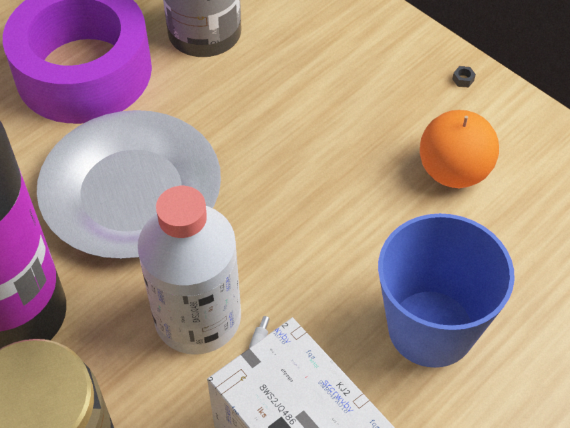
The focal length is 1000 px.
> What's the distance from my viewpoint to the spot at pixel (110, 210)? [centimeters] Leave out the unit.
76.5
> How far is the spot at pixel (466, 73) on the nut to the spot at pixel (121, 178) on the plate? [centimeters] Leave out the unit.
30.1
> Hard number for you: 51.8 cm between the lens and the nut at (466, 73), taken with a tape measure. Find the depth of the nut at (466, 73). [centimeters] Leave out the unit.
51.8
